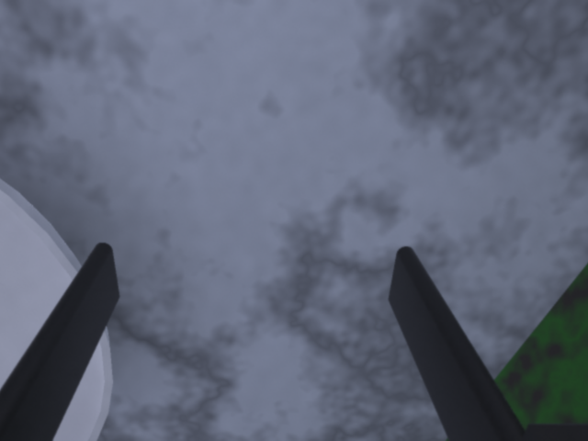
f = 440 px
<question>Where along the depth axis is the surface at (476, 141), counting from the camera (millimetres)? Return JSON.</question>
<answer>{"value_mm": 180}</answer>
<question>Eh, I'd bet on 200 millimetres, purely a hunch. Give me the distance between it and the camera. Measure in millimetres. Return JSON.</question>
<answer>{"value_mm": 180}</answer>
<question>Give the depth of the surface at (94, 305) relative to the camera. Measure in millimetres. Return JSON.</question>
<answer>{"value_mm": 98}</answer>
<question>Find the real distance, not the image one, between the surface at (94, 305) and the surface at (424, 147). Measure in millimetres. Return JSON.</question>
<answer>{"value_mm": 135}</answer>
